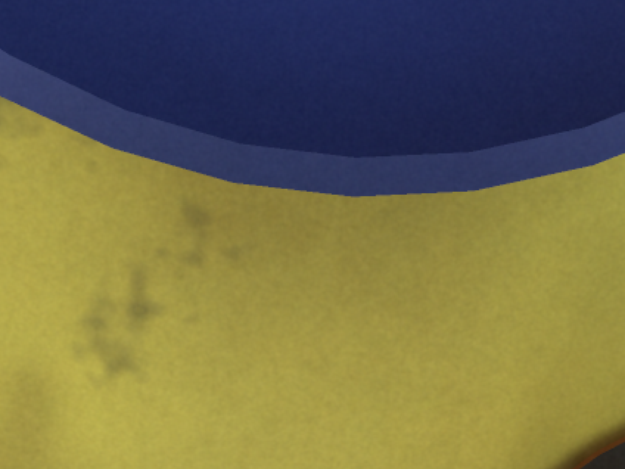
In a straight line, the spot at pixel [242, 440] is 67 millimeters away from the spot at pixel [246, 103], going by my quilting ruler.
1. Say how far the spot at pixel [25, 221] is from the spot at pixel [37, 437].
34 millimeters
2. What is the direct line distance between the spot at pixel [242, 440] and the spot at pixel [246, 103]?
67 millimeters
